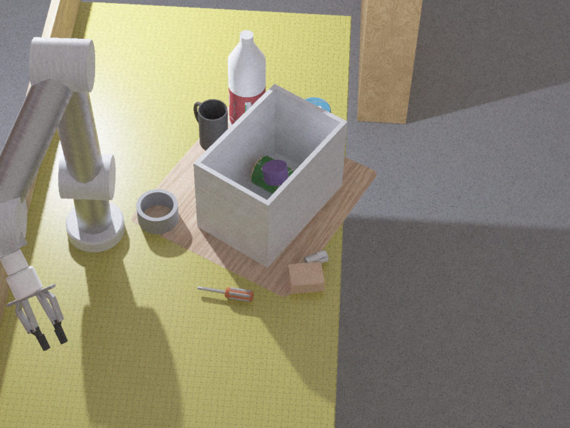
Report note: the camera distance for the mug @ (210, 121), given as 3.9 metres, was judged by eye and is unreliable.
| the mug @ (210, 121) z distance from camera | 2.9 metres |
